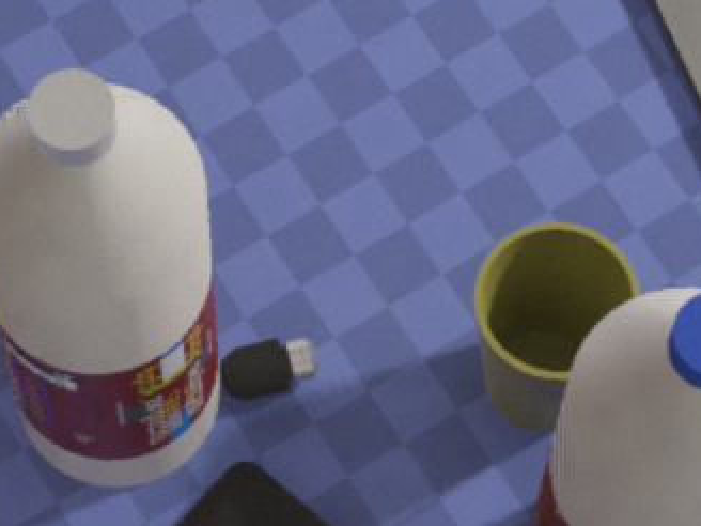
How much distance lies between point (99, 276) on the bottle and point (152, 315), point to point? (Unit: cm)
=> 4.5 centimeters
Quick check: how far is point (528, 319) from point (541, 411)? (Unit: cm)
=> 5.3 centimeters
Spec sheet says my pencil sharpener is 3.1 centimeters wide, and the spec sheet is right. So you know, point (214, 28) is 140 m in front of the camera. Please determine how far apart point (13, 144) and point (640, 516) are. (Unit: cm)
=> 25.6 centimeters
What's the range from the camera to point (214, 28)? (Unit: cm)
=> Roughly 143.4 centimeters. The 140 m figure must have the wrong number or unit.
